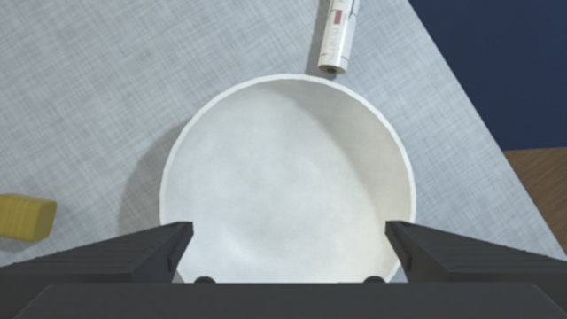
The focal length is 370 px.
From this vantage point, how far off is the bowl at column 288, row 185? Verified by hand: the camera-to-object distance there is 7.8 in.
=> That's 7.8 in.
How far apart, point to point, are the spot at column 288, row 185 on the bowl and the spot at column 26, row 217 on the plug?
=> Straight line: 4.9 in.
